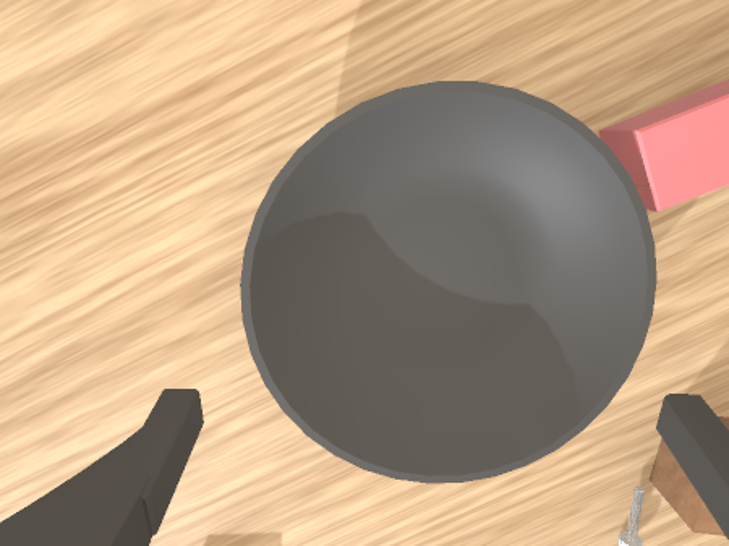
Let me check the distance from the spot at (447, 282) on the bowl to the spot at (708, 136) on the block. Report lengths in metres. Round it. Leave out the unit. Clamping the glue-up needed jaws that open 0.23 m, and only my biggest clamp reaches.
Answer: 0.09
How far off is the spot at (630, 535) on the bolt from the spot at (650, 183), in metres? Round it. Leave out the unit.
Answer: 0.15
